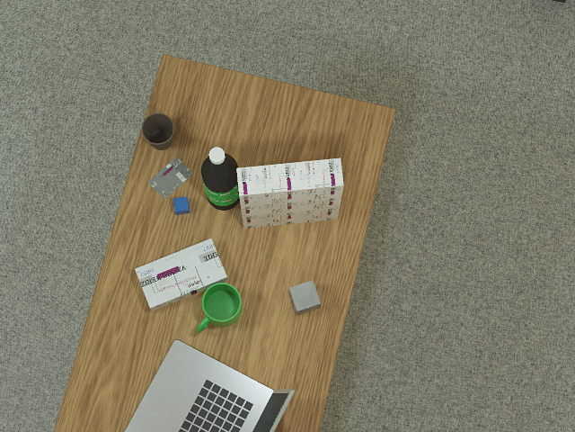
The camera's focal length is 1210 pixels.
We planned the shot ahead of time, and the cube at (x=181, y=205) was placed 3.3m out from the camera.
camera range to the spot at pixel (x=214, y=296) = 3.28m
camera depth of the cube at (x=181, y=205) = 3.3m
